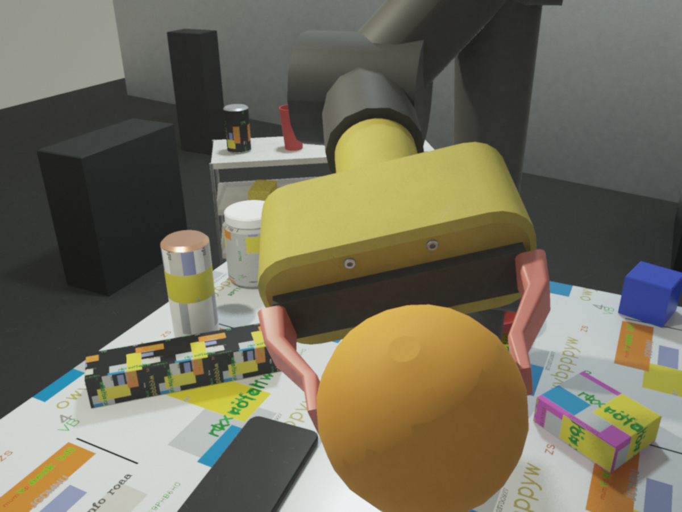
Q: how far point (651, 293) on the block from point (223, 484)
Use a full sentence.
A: Measured point to point, point (651, 293) on the block and point (223, 484) are 54.6 cm apart.
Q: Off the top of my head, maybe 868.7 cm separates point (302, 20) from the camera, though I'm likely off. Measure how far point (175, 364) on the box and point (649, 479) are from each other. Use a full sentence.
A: The Euclidean distance from point (175, 364) on the box to point (649, 479) measures 46.3 cm.
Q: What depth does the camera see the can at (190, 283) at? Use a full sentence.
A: The z-distance from the camera to the can at (190, 283) is 71.1 cm.
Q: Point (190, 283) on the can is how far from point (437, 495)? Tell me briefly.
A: Point (190, 283) on the can and point (437, 495) are 55.6 cm apart.
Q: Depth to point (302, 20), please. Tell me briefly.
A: Point (302, 20) sits 413.8 cm from the camera.
